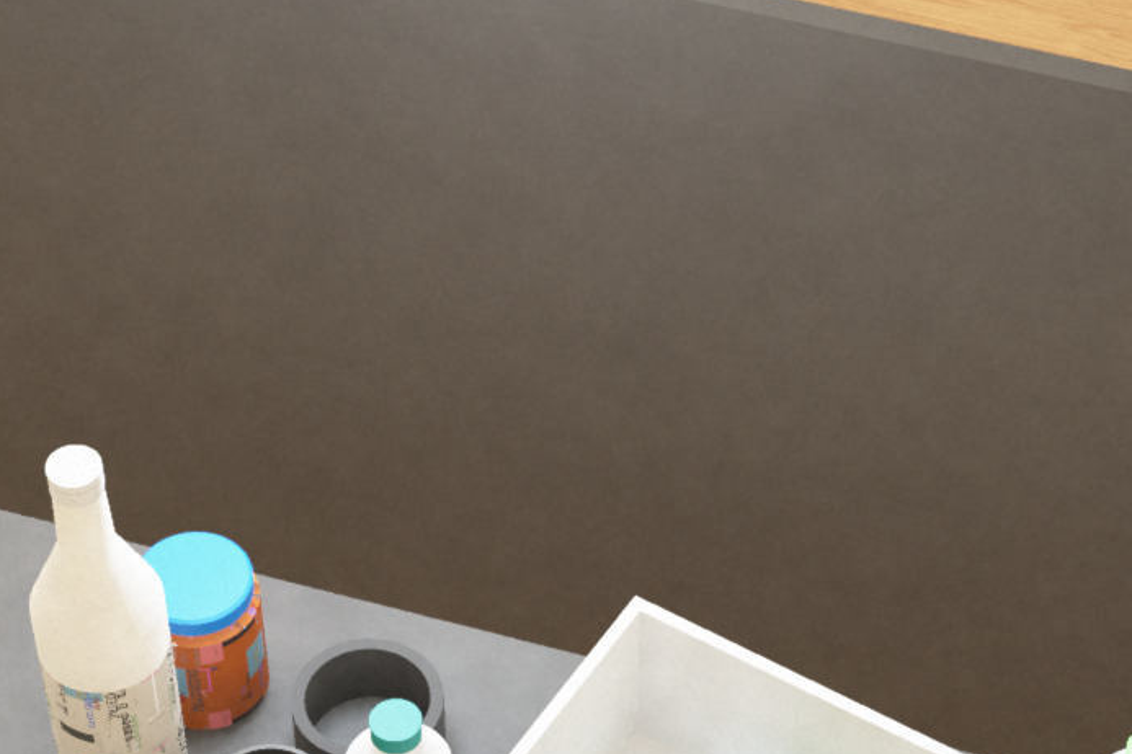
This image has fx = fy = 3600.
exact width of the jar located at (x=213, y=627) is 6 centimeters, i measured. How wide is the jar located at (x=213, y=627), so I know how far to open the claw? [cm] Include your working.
Physical size = 6.0 cm, as given
So the width is 6.0 cm.
